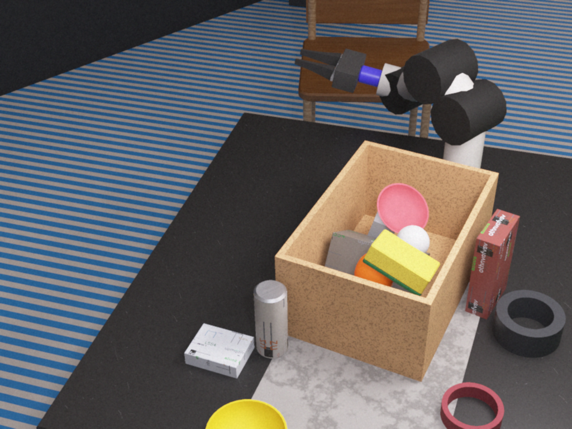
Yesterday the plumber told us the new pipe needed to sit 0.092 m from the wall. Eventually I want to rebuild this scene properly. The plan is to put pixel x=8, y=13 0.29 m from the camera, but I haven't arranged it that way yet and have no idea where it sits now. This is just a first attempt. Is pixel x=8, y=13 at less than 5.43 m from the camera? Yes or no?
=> yes
